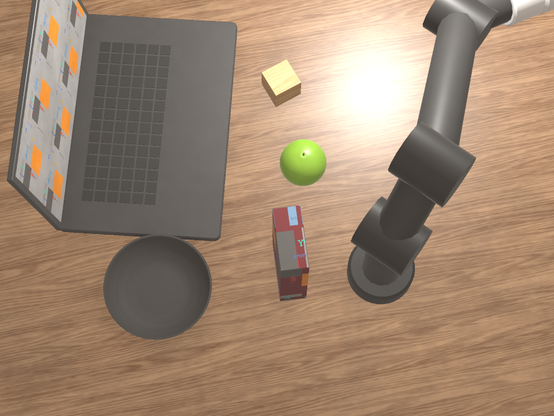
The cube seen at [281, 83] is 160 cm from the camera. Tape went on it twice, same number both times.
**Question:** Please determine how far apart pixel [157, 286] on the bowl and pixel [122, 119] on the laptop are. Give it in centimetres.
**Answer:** 24

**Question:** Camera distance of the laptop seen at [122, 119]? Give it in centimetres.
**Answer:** 161

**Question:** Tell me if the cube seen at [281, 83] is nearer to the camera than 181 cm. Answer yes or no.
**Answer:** yes

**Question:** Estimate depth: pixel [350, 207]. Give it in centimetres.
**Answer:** 159

